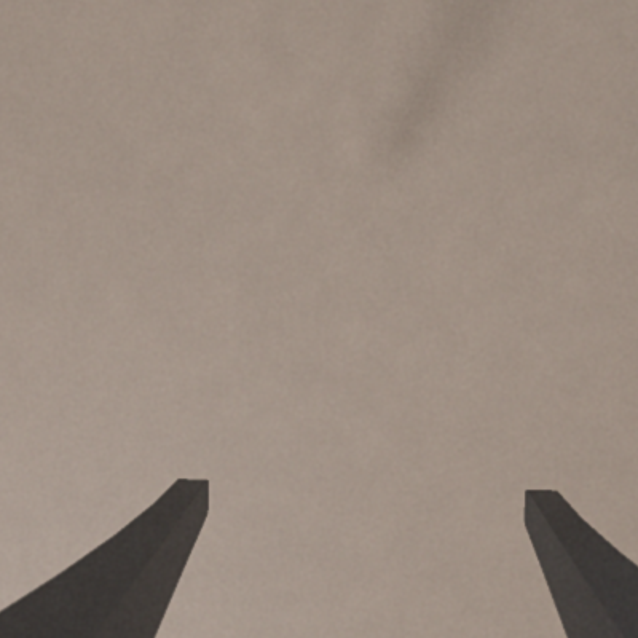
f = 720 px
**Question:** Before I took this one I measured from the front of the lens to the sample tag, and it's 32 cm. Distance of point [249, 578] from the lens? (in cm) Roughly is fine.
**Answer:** around 24 cm

